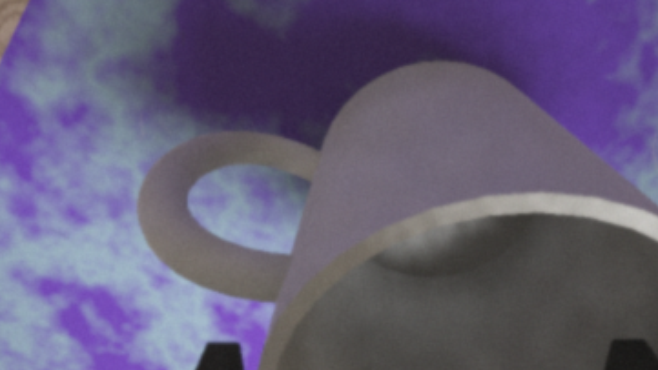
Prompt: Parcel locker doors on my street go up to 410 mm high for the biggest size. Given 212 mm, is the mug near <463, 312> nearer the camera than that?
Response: Yes.

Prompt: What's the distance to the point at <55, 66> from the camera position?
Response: 178 mm.

